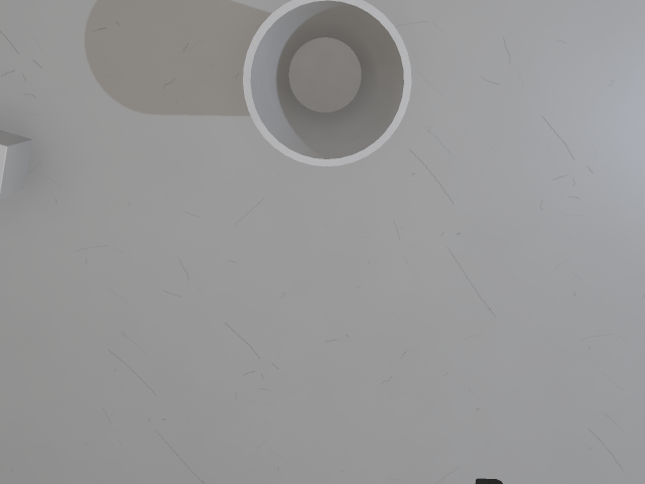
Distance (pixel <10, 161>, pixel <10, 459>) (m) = 0.213
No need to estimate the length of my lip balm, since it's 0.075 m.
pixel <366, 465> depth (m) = 0.418
